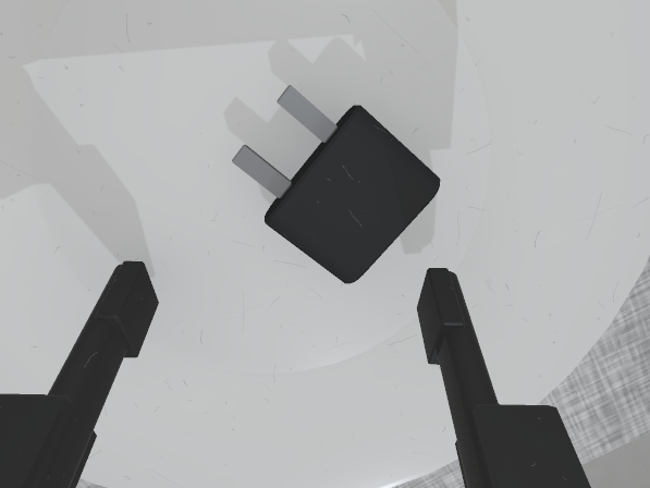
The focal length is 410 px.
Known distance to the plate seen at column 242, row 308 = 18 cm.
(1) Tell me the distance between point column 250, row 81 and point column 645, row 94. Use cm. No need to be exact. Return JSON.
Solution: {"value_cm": 14}
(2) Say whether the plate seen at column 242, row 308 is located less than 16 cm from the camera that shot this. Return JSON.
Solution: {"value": false}
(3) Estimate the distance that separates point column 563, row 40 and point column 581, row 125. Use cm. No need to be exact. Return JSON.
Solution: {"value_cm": 3}
